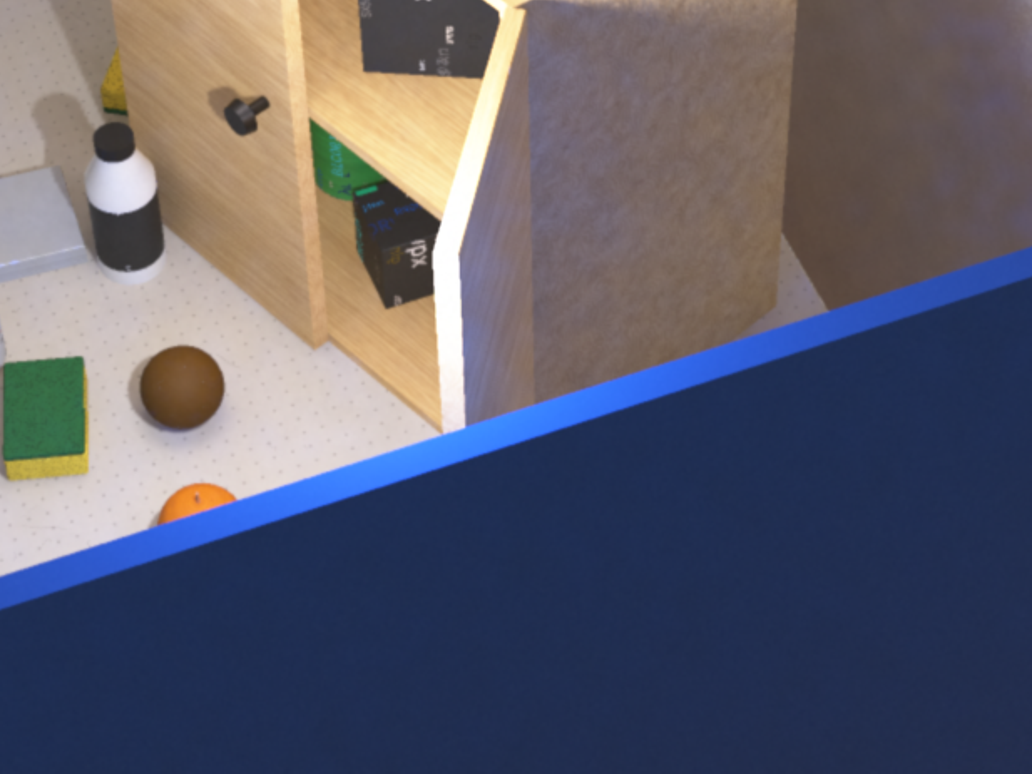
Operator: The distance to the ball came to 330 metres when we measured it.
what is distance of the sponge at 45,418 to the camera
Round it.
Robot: 2.4 metres
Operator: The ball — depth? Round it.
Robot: Roughly 2.4 metres. The 330 metres figure must have the wrong number or unit.
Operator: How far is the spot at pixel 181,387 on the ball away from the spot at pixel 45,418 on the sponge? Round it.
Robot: 0.1 metres
